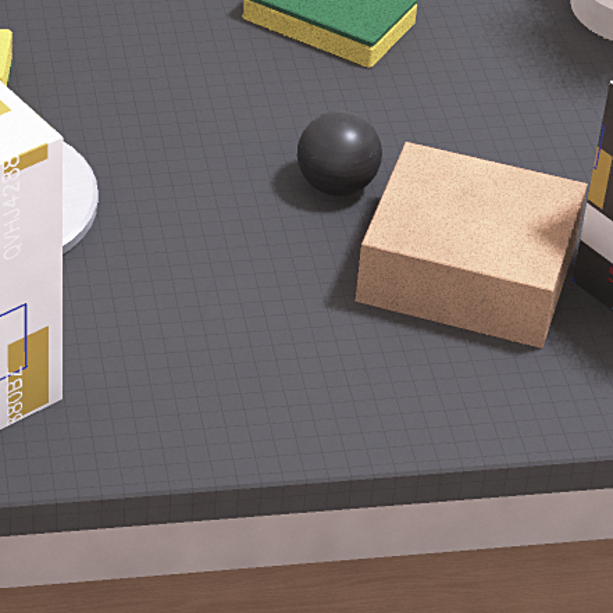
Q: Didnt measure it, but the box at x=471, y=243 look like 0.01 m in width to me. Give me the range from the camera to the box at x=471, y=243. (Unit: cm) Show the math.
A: Physical size ≈ 13.0 cm
Endpoints: (372, 217), (568, 266)
Size in pixels = √((568 - 372)² + (266 - 217)²) = 202 px
Focal length ≈ 2320 px
Distance from the camera = focal length · physical size / size in pixels = 2320 · 13.0 / 202 = 149.3 cm
